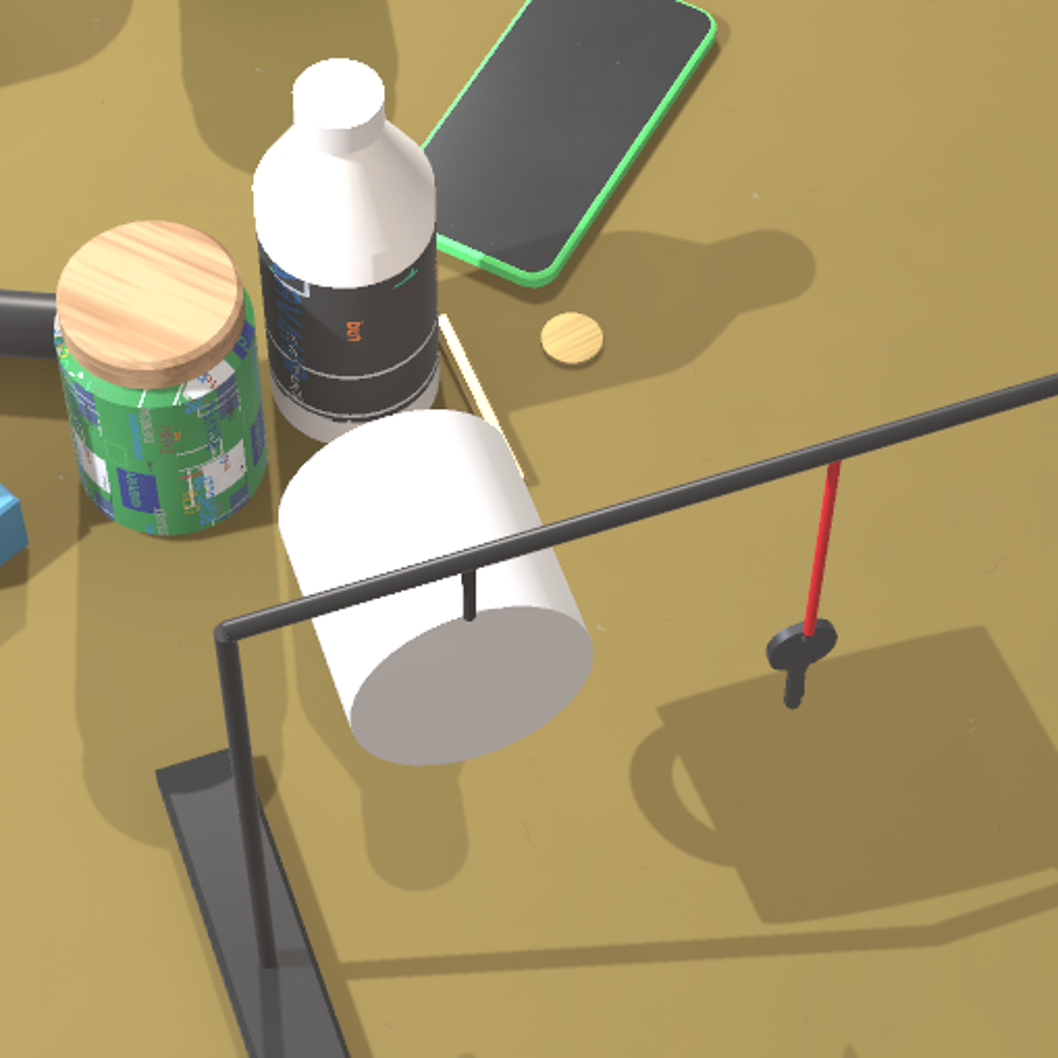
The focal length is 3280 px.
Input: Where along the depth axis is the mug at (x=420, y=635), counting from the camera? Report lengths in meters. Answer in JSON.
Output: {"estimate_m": 0.929}
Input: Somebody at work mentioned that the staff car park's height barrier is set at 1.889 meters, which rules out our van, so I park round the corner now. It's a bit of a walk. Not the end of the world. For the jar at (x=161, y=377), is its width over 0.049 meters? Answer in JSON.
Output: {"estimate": true}
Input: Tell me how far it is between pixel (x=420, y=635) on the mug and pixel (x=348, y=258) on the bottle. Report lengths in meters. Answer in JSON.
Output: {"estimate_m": 0.206}
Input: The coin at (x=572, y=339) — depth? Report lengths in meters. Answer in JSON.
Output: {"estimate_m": 1.214}
